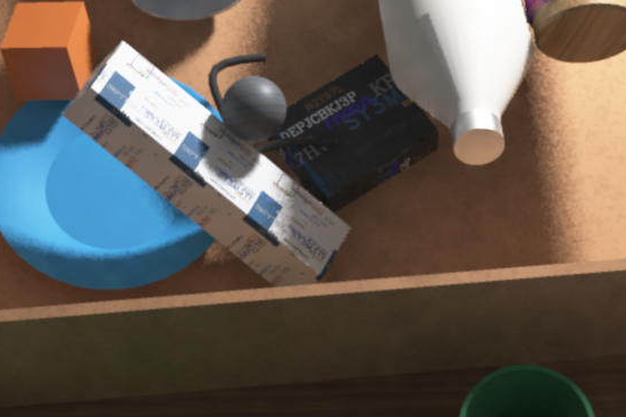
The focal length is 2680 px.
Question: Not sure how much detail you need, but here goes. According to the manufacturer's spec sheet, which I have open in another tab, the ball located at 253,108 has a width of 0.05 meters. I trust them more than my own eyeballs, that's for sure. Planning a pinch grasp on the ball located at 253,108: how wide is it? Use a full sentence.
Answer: The ball located at 253,108 measures 0.05 meters across.

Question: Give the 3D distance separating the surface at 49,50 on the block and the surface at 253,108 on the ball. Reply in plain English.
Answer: Straight-line distance, the surface at 49,50 on the block to the surface at 253,108 on the ball: 0.2 meters.

